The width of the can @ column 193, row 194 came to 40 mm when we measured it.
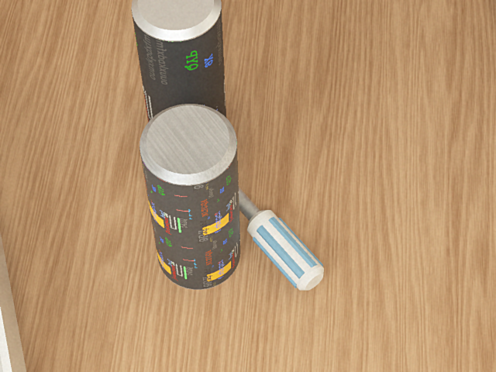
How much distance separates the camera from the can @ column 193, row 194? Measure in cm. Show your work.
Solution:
Actual span ≈ 4.0 cm (as stated)
Edges: (148, 199), (238, 194)
Span in pixels = sqrt((238 - 148)^2 + (199 - 194)^2) = 90 px
Focal length ≈ 1130 px
Depth = focal length * actual span / span in pixels = 1130 * 4.0 / 90 = 50.2 cm
